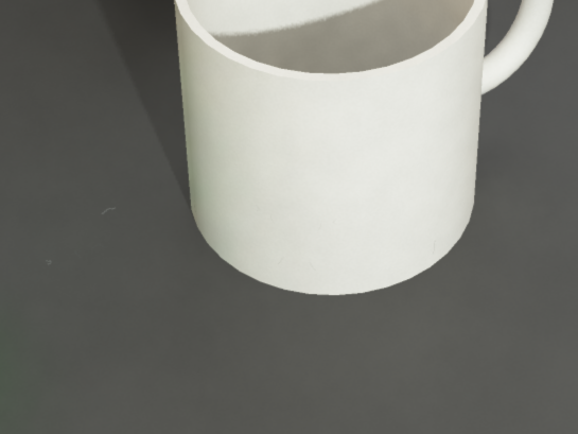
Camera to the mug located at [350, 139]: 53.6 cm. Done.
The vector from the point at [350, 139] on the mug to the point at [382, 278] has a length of 6.1 cm.
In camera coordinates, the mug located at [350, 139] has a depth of 53.6 cm.
